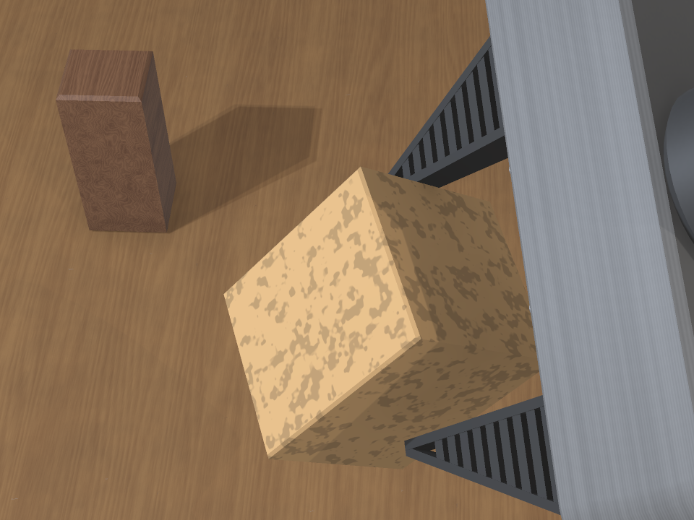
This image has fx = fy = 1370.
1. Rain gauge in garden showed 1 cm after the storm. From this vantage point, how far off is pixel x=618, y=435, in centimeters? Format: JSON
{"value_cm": 28.1}
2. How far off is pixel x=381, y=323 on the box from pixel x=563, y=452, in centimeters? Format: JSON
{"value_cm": 6.3}
